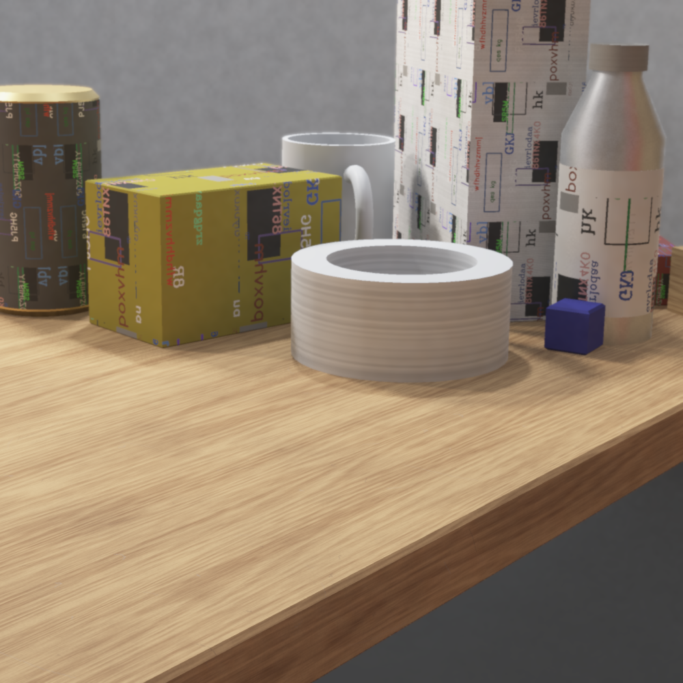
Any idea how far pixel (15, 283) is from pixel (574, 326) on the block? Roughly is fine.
The Euclidean distance from pixel (574, 326) on the block to pixel (15, 283) measures 12 inches.

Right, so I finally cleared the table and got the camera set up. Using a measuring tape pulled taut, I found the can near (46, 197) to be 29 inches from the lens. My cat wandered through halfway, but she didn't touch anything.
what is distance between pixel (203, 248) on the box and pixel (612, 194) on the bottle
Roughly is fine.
Taking depth into account, pixel (203, 248) on the box and pixel (612, 194) on the bottle are 8 inches apart.

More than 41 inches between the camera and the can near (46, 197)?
No

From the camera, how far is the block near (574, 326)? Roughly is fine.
Relative to the camera, the block near (574, 326) sits at a depth of 27 inches.

